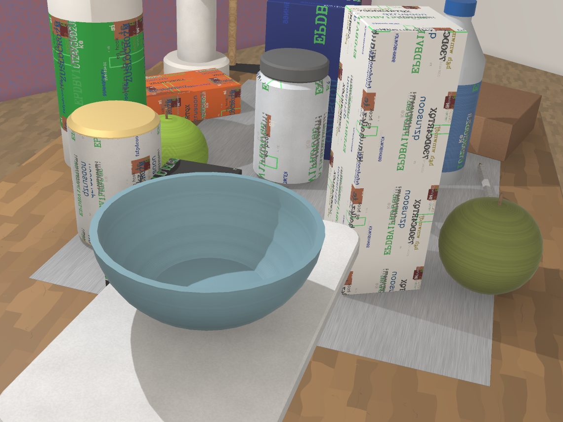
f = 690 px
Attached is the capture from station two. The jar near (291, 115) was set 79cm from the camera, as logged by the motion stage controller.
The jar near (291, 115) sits 79cm from the camera.
